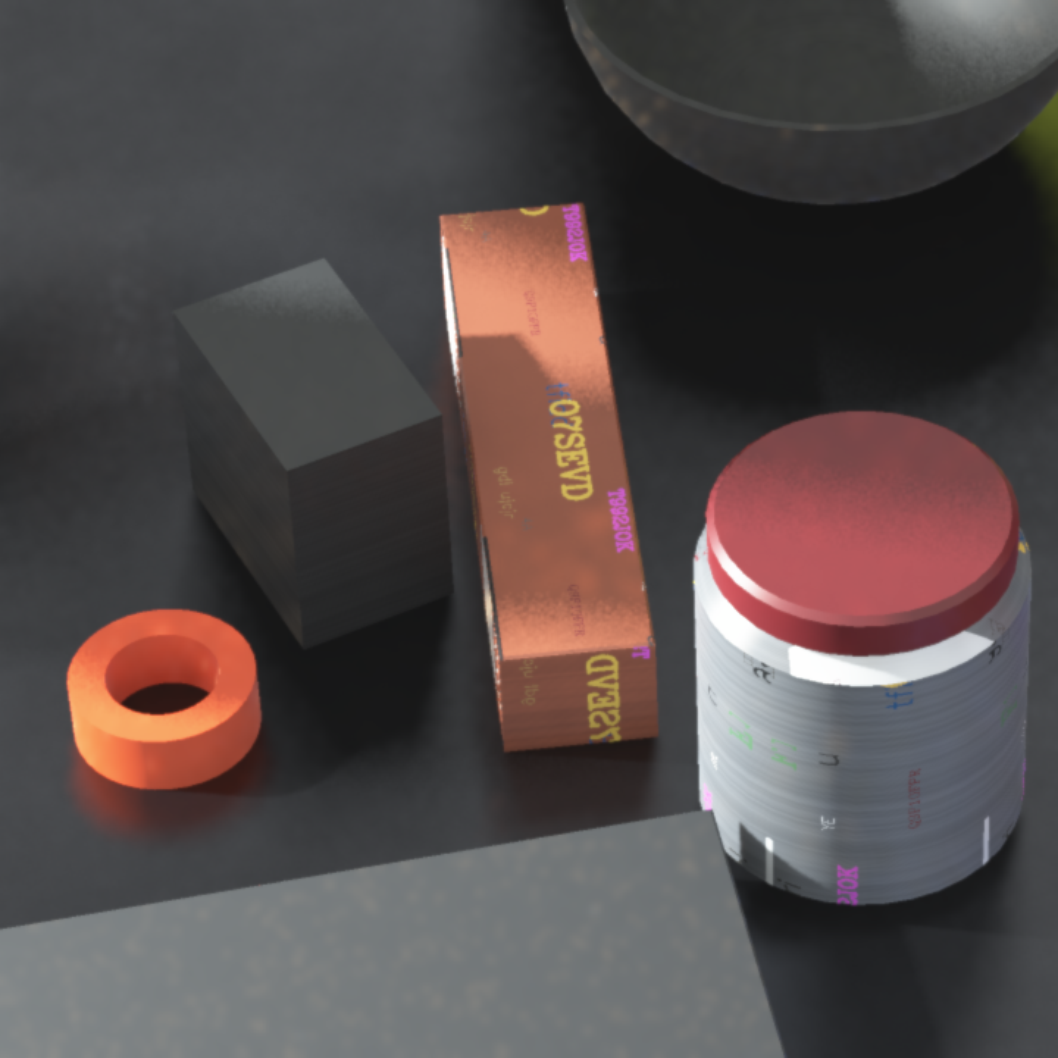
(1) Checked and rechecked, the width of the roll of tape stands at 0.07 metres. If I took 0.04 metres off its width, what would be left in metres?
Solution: 0.03
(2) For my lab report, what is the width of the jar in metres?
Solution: 0.12
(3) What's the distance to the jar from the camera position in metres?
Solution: 1.91
